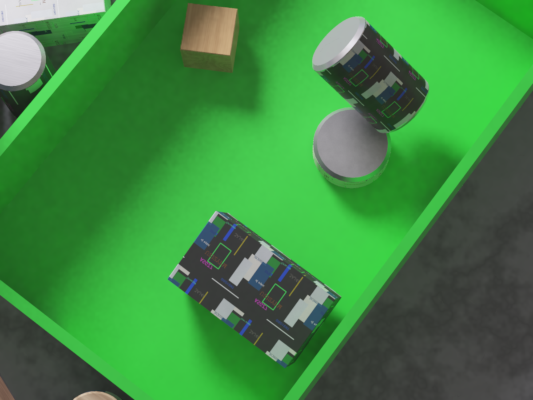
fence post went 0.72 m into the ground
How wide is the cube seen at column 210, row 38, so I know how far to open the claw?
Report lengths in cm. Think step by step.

Distance ≈ 134.4 cm
Opposite edges: (182, 34), (236, 41)
Span in pixels = √((236 - 182)² + (41 - 34)²) = 54 px
Focal length ≈ 1230 px
Real span = distance × span in pixels / focal length = 134.4 × 54 / 1230 = 5.9 cm
